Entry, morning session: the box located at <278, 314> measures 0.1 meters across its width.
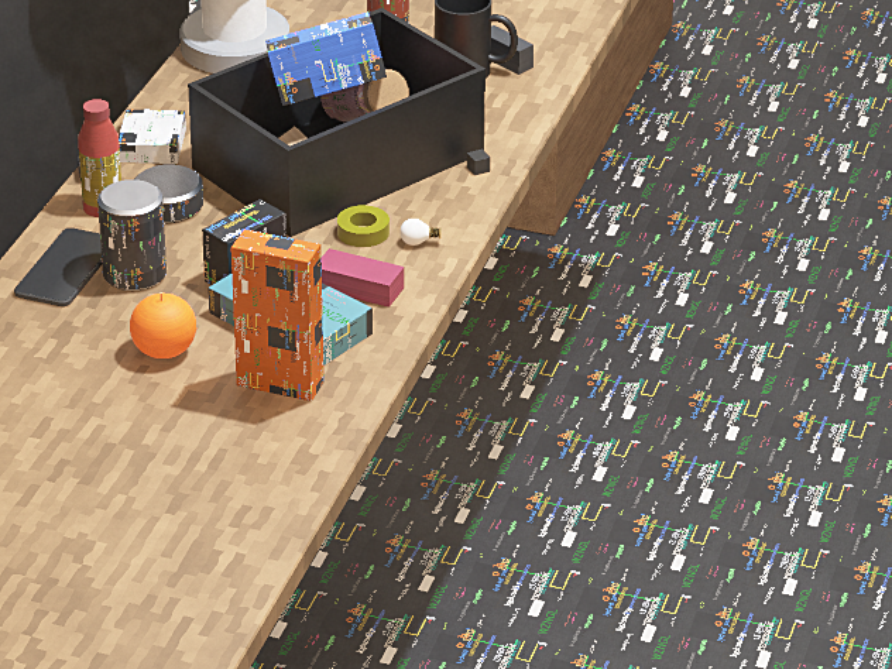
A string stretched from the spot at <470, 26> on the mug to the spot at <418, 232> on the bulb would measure 0.41 meters.
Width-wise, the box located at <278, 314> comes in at 0.1 meters.
